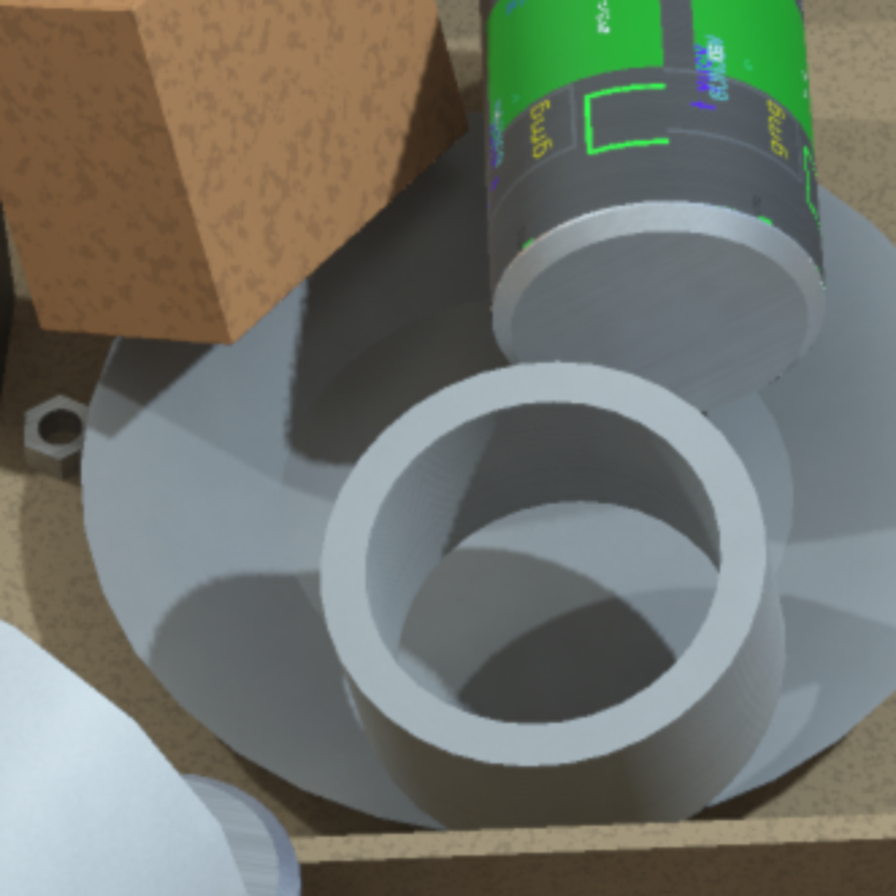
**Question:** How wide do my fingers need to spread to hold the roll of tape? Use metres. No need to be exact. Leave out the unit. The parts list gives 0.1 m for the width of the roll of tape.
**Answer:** 0.1

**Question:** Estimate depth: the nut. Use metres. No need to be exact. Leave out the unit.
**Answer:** 1.5

